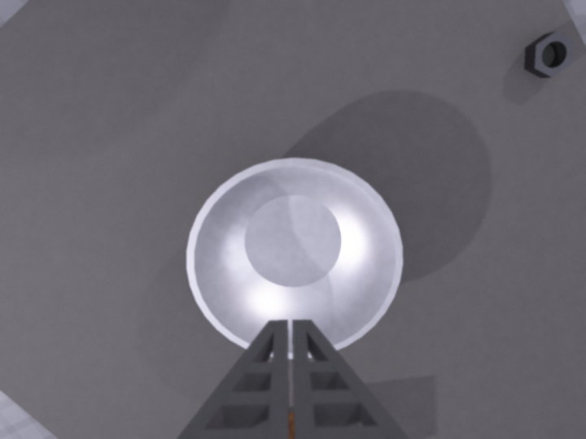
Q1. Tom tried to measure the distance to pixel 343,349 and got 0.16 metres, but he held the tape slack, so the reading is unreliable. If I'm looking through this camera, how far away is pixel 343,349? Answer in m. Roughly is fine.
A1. 0.22

